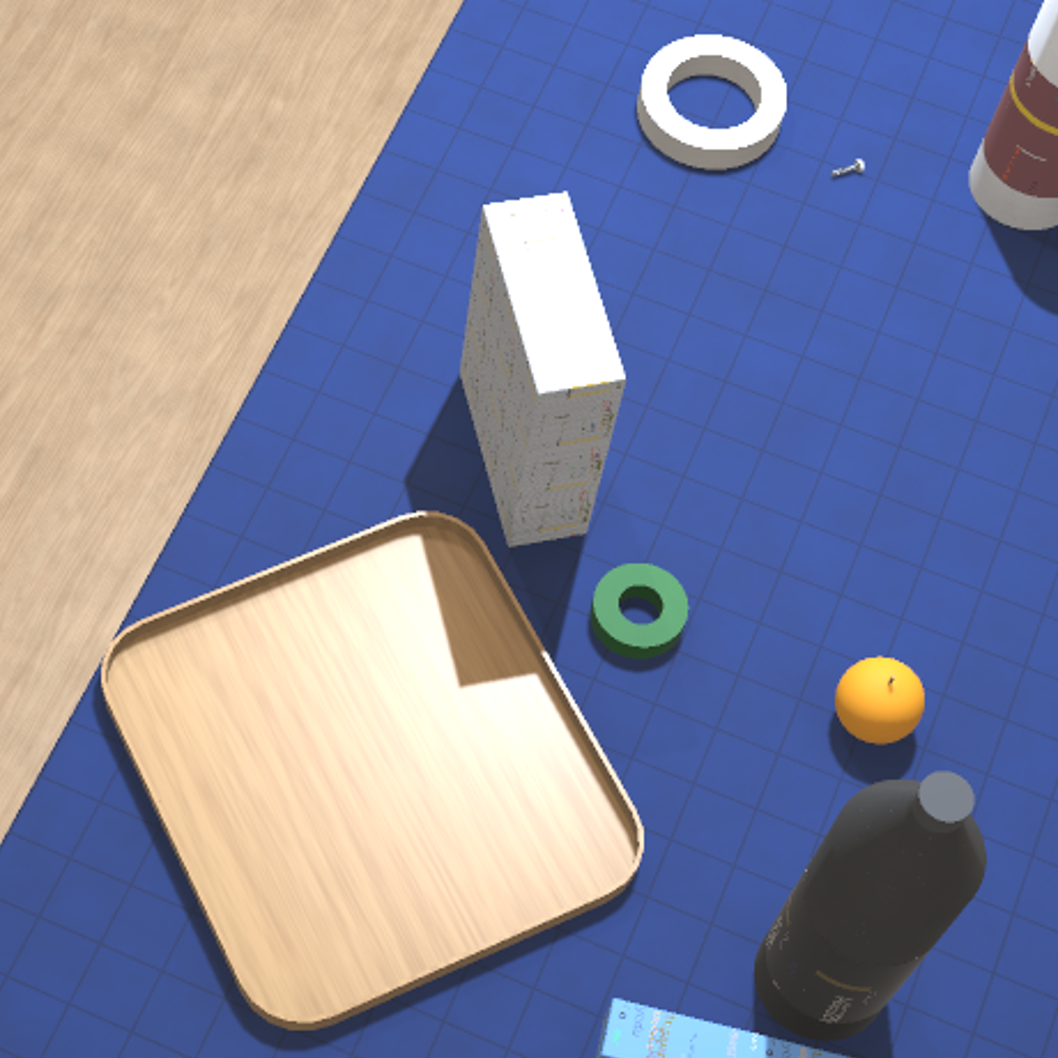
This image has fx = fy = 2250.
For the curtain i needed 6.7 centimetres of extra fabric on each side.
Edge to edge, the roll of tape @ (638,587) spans 7 centimetres.
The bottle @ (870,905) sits 127 centimetres from the camera.
